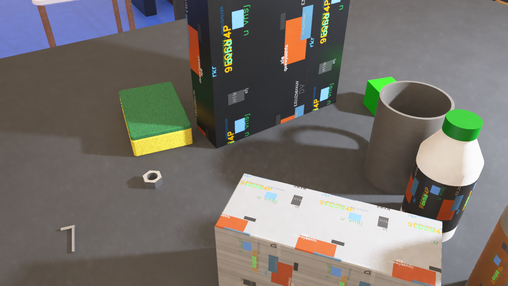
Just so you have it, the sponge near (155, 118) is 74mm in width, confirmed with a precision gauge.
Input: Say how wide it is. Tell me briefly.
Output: 74mm wide.
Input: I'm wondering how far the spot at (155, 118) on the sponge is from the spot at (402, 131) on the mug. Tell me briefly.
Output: 292mm
